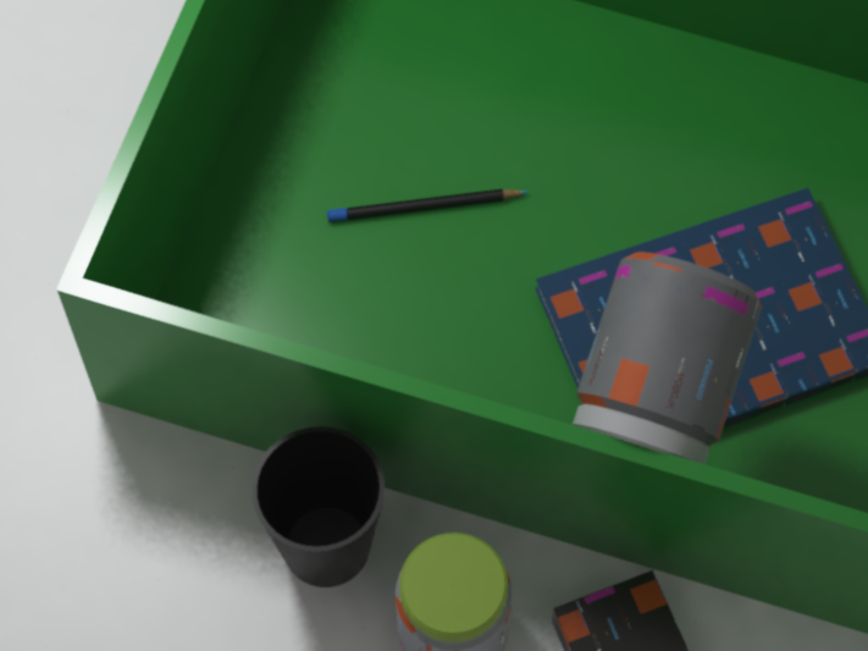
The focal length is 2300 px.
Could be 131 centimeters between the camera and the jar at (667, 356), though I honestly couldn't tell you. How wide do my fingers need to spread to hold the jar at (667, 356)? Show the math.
Depth ~ 133.8 cm
Edges: (597, 332), (738, 378)
Size in pixels = sqrt((738 - 597)**2 + (378 - 332)**2) = 148 px
Actual size = depth * size in pixels / focal length = 133.8 * 148 / 2300 = 8.6 cm
